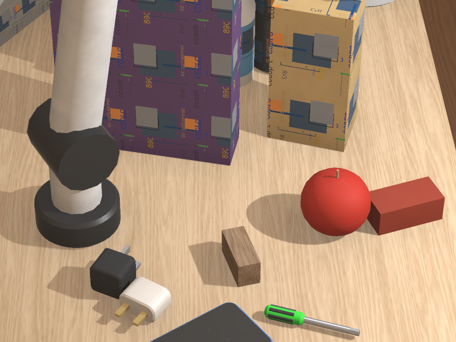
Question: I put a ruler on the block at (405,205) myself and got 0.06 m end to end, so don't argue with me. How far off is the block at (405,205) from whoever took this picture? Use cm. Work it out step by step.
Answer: Real size ~ 6.0 cm (your figure)
Edge pixels: (368, 214), (443, 195)
Size in the image = sqrt((443 - 368)**2 + (214 - 195)**2) = 77 px
Focal length ~ 1460 px
Depth = focal length * real size / size in the image = 1460 * 6.0 / 77 = 113.8 cm
